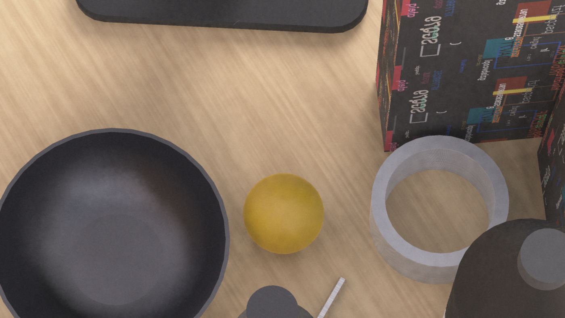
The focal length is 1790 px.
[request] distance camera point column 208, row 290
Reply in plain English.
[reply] Maybe 1.23 m.
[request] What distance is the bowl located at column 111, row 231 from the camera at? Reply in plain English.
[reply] About 1.27 m.
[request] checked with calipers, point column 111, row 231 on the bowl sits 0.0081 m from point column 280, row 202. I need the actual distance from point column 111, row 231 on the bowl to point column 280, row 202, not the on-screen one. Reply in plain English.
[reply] I think there's been a mix-up: it looks like 0.13 m, not 0.0081 m.
